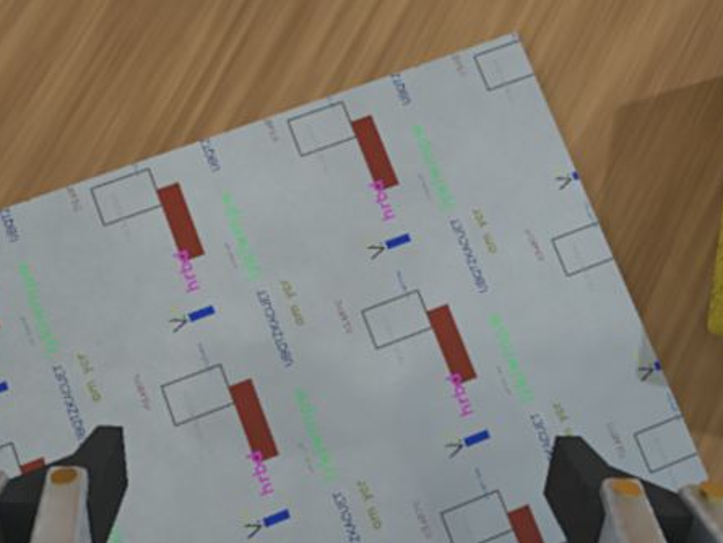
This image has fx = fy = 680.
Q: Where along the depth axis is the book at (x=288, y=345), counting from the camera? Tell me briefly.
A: The scene depth at the book at (x=288, y=345) is 7.7in.
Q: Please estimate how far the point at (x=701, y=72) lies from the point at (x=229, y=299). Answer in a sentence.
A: In the real scene, the point at (x=701, y=72) and the point at (x=229, y=299) are separated by 6.9in, point to point.
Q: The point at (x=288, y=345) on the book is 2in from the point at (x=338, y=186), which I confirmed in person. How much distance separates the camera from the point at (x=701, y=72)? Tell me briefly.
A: The scene depth at the point at (x=701, y=72) is 9.7in.
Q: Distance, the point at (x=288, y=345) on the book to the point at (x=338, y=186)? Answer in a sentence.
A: A string stretched from the point at (x=288, y=345) on the book to the point at (x=338, y=186) would measure 2in.
